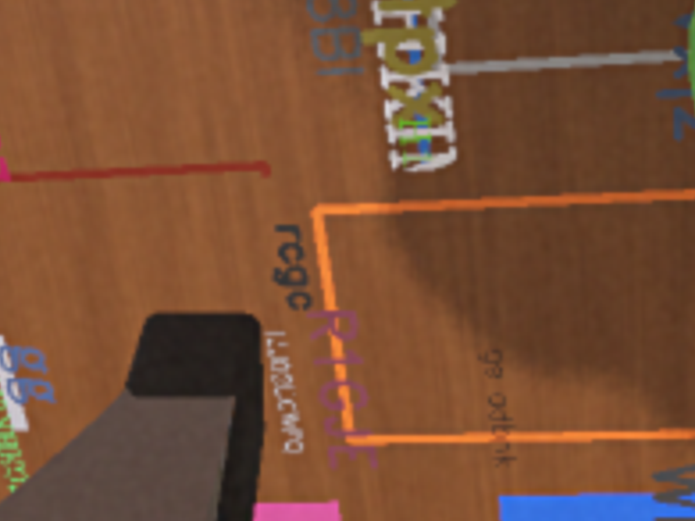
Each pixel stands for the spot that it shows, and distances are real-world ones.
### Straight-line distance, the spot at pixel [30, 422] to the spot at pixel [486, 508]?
90 millimetres.

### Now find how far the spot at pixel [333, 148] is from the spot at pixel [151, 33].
36 millimetres.

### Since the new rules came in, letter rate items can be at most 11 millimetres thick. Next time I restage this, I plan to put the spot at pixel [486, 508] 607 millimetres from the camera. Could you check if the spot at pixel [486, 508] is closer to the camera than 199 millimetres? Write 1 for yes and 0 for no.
0

